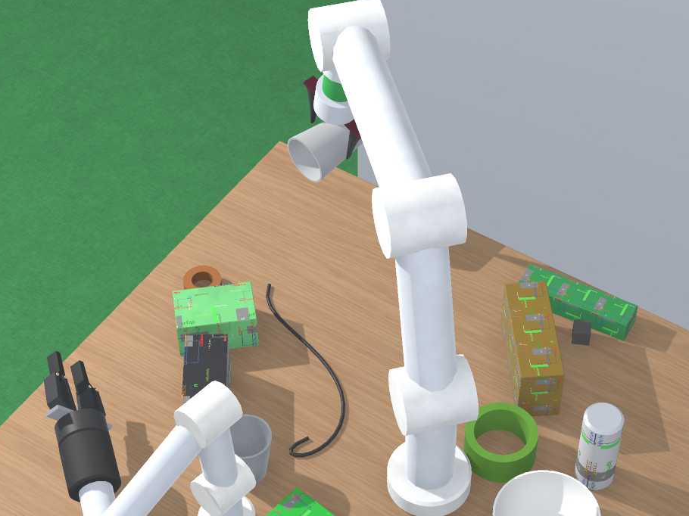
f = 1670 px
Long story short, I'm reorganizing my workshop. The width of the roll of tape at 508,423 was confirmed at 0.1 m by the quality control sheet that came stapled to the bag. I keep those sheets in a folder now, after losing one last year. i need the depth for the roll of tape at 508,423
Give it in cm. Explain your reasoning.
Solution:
Physical span ≈ 10.0 cm (your figure)
Edges: (464, 440), (536, 445)
Apparent span = √((536 - 464)² + (445 - 440)²) = 72 px
Depth = focal length · physical span / apparent span = 1670 · 10.0 / 72 = 231.9 cm
